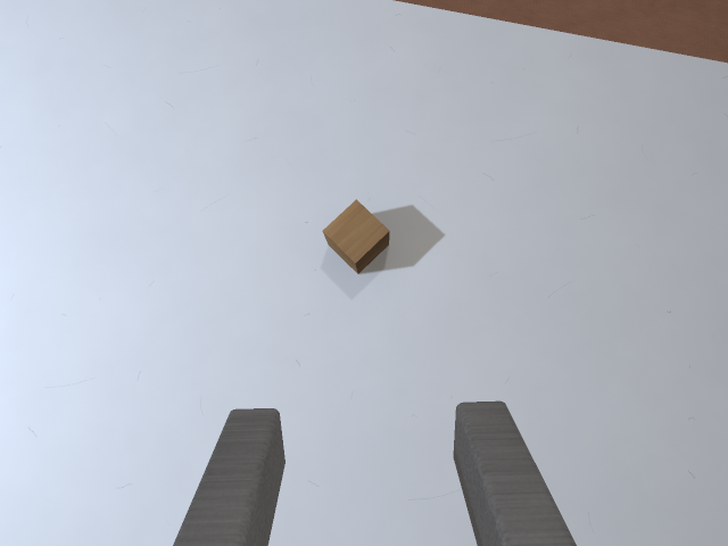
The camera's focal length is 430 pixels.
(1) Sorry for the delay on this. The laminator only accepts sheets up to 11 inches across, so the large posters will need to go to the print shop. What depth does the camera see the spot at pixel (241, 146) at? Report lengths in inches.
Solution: 16 inches.
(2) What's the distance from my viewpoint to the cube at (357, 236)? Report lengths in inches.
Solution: 13 inches.
